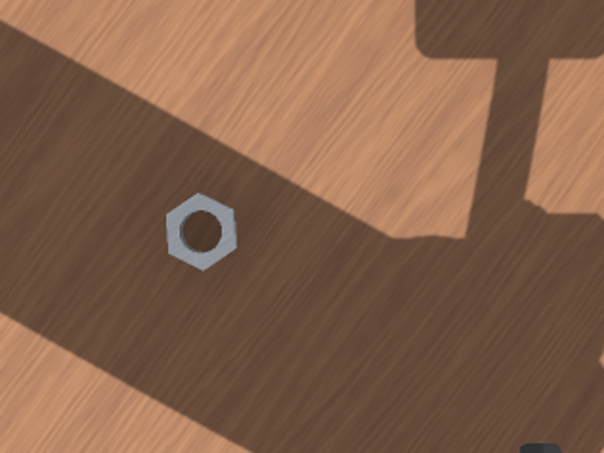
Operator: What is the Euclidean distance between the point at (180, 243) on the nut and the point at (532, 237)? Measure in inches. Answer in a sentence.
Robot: The distance is about 5.3 in.
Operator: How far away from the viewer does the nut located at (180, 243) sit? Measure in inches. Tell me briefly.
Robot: 18.3 in or so.
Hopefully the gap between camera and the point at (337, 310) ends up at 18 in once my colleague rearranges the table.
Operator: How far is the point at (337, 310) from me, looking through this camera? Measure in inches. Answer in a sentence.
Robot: The depth is 18.8 in.
